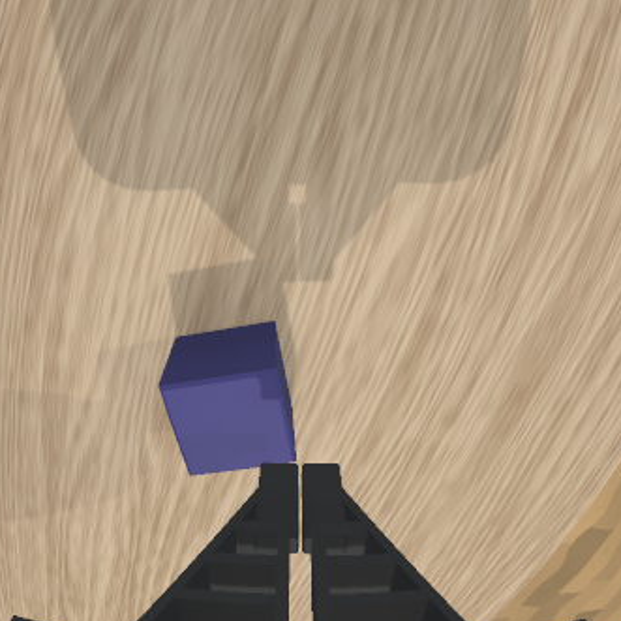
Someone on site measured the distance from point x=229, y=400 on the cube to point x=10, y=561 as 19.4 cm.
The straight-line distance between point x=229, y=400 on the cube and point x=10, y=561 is 19.4 cm.
